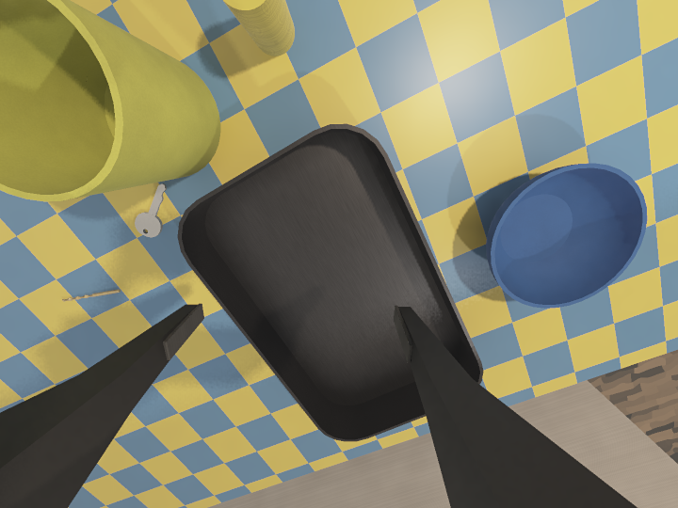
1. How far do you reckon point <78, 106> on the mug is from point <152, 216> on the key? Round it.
0.08 m
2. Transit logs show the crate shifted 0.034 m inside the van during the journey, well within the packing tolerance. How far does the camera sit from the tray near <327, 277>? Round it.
0.25 m
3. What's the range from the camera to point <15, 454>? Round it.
0.06 m
